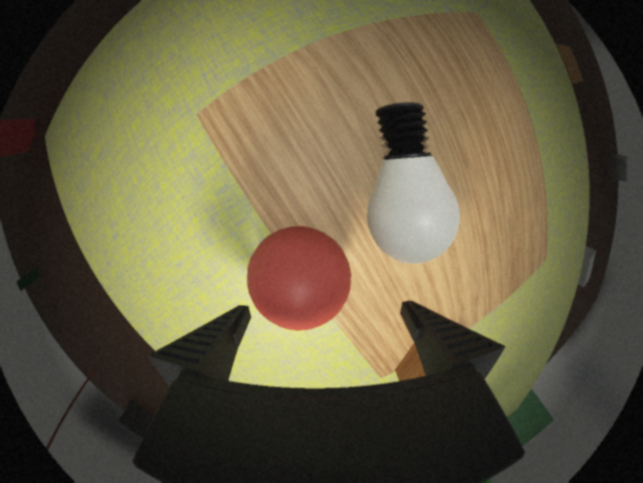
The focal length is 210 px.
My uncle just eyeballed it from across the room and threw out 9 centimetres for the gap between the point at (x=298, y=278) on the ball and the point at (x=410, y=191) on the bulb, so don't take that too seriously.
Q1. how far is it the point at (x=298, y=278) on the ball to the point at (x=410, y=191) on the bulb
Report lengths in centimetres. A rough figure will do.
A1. 6 centimetres

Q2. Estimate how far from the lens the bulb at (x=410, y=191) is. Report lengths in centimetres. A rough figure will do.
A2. 8 centimetres

